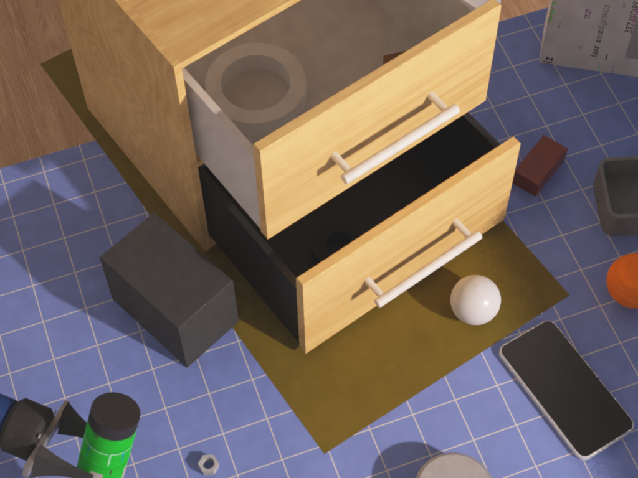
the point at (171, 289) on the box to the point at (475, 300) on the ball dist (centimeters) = 34
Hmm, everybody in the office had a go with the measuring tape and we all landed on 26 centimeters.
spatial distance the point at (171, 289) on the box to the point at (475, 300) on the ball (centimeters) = 26
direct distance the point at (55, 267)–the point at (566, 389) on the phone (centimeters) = 47
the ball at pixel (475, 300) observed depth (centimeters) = 111
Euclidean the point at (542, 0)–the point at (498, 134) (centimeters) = 105
